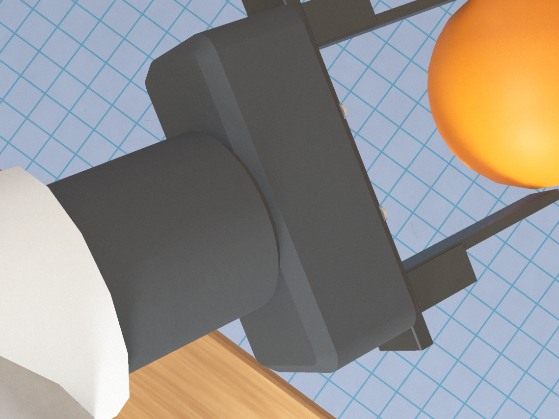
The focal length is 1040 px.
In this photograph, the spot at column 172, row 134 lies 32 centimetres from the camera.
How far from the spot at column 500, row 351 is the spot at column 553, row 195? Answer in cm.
109.3 centimetres
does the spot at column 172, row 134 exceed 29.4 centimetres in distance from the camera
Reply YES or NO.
YES
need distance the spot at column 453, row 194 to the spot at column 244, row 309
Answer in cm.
116.7 centimetres
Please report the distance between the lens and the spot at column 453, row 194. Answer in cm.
143.3 centimetres
